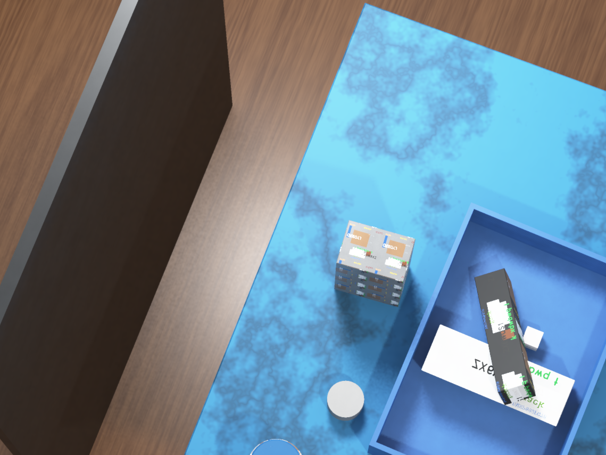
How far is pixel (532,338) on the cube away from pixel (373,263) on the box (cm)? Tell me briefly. Estimated: 28 cm.
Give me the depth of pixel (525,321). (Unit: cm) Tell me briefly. Pixel (525,321) sits about 333 cm away.
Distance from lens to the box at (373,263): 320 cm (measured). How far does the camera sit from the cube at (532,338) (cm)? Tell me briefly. 332 cm.
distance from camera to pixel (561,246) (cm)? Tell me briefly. 331 cm from the camera.
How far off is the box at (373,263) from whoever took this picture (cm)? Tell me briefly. I'll go with the given 320 cm.
